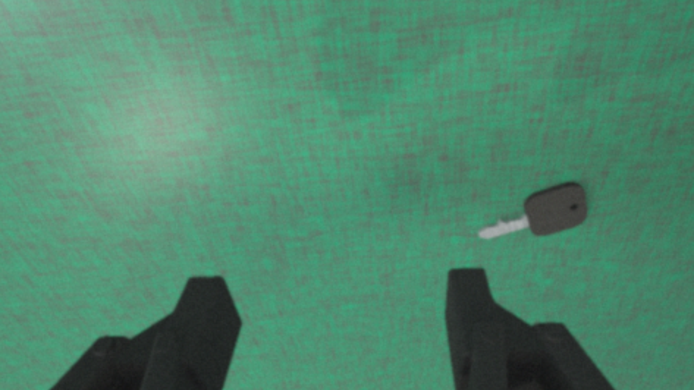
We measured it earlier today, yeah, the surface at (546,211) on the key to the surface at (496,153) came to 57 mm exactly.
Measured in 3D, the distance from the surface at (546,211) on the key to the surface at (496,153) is 57 mm.
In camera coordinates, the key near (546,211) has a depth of 255 mm.
